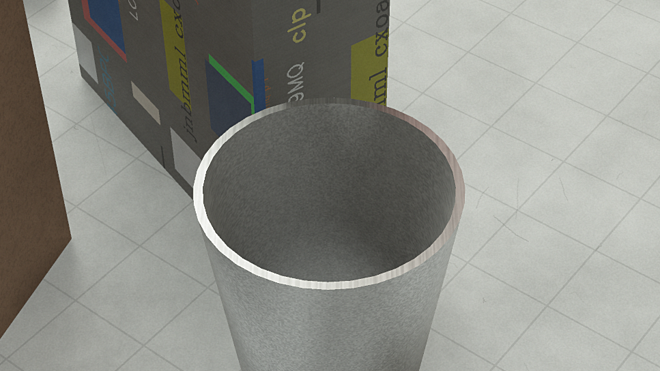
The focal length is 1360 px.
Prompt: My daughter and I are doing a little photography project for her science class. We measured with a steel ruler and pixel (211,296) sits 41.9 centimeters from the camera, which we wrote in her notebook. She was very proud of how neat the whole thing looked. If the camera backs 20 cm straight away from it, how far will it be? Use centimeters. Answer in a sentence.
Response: Going by the figure you gave, it's 61.9 cm.

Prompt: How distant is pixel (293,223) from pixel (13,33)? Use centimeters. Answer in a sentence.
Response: The 3D distance between pixel (13,33) and pixel (293,223) comes to 9.2 cm.

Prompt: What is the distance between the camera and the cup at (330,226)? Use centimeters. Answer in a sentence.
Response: The range from the camera to the cup at (330,226) is 38.3 cm.

